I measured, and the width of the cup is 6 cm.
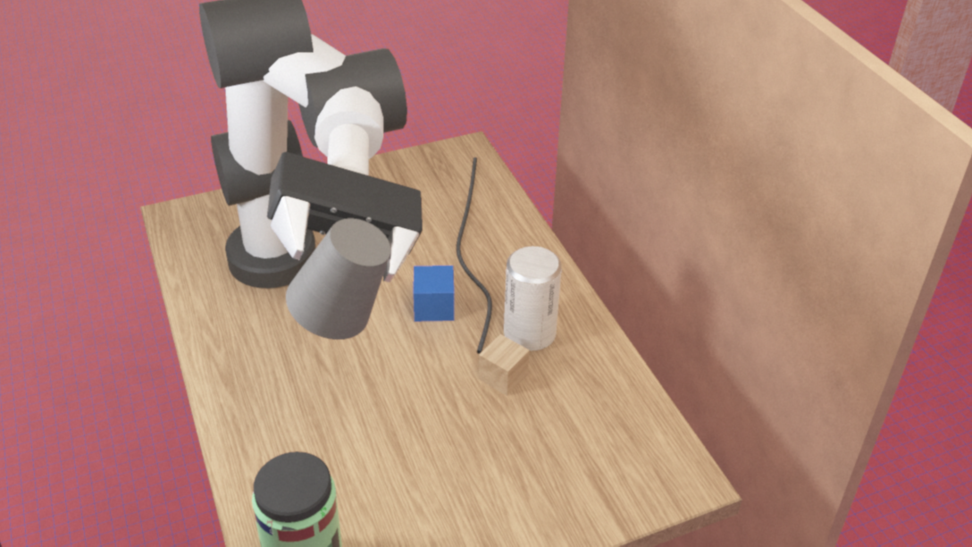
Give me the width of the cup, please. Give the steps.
True size = 6.0 cm (your figure)
There's nothing to calculate: the width is 6.0 cm.
